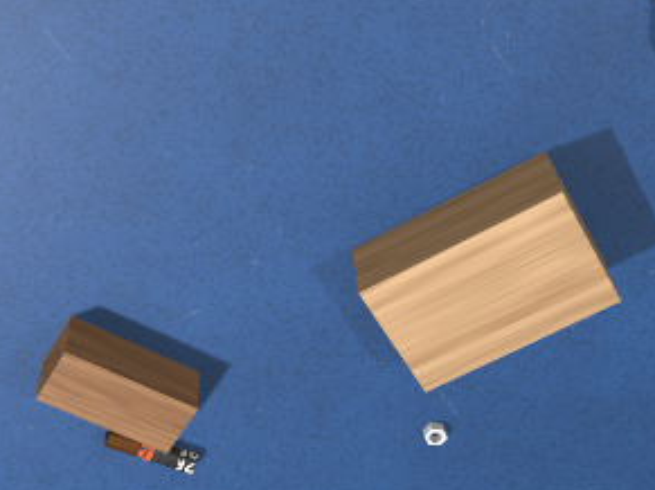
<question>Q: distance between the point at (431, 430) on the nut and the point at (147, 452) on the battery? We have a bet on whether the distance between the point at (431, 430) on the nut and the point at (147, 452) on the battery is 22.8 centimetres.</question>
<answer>13.5 centimetres</answer>
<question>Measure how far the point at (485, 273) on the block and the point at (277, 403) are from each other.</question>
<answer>13.1 centimetres</answer>
